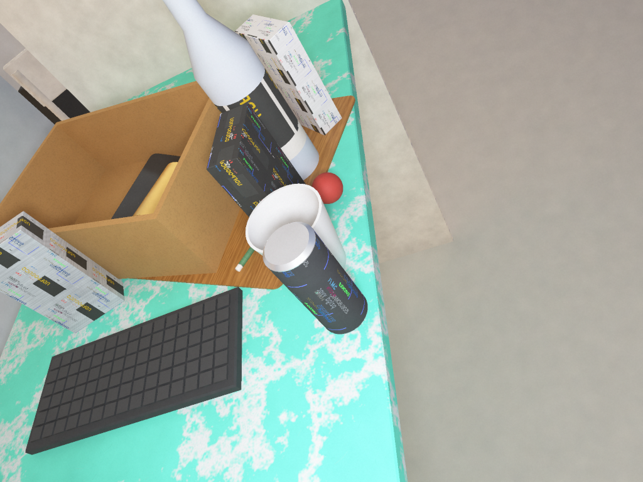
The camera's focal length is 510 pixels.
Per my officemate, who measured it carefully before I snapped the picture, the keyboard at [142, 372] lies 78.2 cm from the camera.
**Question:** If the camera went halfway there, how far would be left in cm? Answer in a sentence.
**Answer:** It works out to 39.1 cm.

